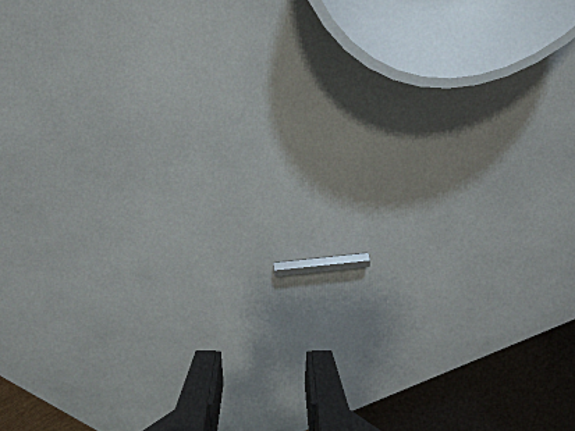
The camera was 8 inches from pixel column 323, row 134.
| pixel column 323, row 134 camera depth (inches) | 8 |
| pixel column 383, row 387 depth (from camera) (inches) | 12 |
